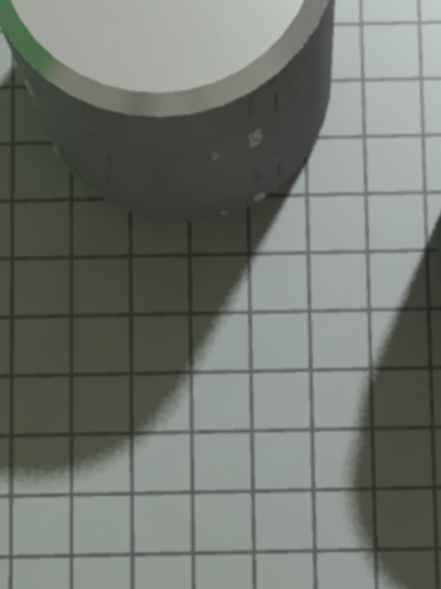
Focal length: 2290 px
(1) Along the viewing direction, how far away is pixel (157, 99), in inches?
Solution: About 18.4 inches.
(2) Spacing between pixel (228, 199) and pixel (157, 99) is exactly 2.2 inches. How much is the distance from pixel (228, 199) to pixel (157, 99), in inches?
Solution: 2.2 inches.
